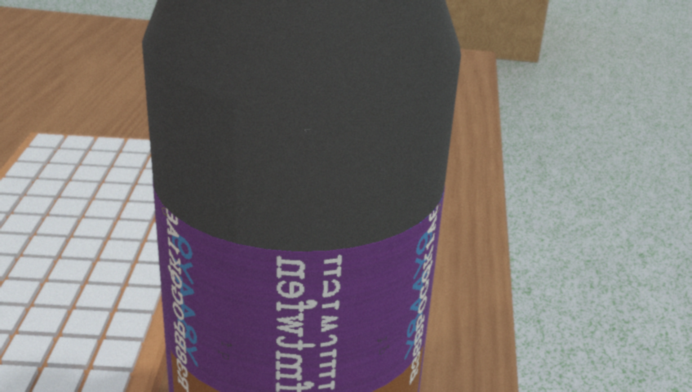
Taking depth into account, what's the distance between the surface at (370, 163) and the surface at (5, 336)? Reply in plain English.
Roughly 242mm in a straight line.
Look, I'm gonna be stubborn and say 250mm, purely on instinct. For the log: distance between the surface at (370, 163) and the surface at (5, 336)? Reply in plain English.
About 242mm.
